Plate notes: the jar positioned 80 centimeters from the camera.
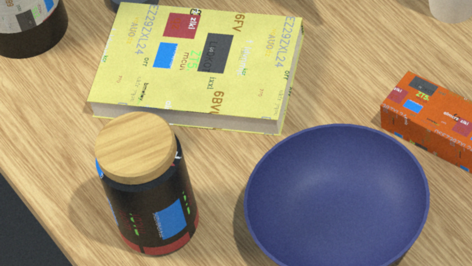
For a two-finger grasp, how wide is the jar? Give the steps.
Distance from the camera ~ 80.0 cm (given)
Edges: (106, 196), (187, 169)
Size in the image = sqrt((187 - 106)**2 + (196 - 169)**2) = 85 px
Focal length ~ 1290 px
Real size = distance from the camera * size in the image / focal length = 80.0 * 85 / 1290 = 5.3 cm
